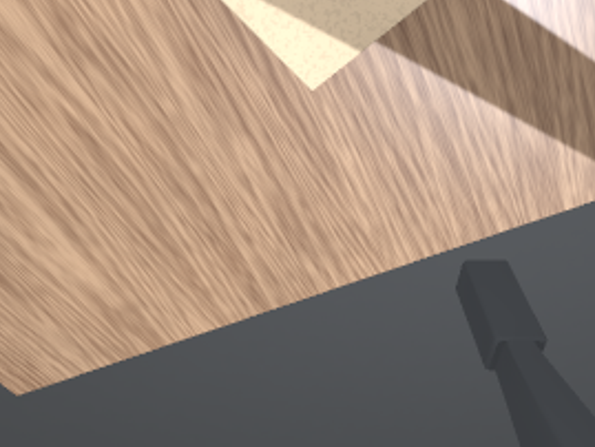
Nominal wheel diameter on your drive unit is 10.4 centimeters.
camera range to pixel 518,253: 171 centimeters
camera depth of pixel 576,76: 35 centimeters
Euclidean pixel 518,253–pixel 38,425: 183.8 centimeters
